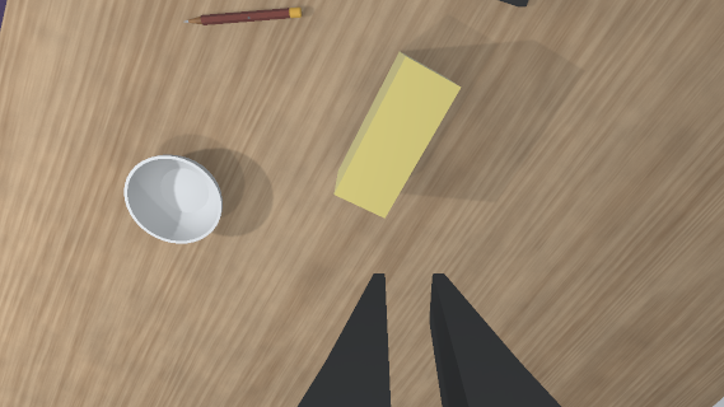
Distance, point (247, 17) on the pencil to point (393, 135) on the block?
~169 mm
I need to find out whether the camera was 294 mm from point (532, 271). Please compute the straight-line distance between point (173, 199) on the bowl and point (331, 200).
About 166 mm apart.
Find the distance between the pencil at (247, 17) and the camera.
It's roughly 387 mm from the lens.
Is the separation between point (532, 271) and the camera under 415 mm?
No.
